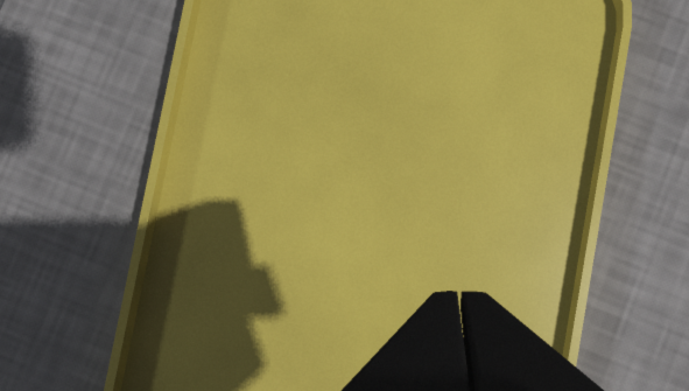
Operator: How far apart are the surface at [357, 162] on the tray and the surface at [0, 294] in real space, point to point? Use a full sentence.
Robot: The segment joining the surface at [357, 162] on the tray and the surface at [0, 294] has a length of 12.8 cm.
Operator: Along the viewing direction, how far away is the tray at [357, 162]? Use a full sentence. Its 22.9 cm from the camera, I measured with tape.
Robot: The tray at [357, 162] is at a depth of 22.9 cm.
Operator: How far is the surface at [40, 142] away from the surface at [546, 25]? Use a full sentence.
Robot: Taking depth into account, the surface at [40, 142] and the surface at [546, 25] are 17.7 cm apart.
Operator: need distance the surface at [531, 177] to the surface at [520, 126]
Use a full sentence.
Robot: Measured point to point, the surface at [531, 177] and the surface at [520, 126] are 1.8 cm apart.
